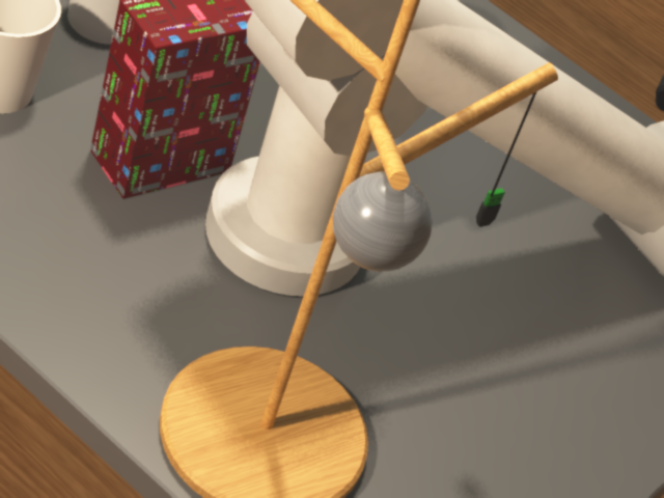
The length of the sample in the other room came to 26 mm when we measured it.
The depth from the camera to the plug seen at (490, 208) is 1234 mm.
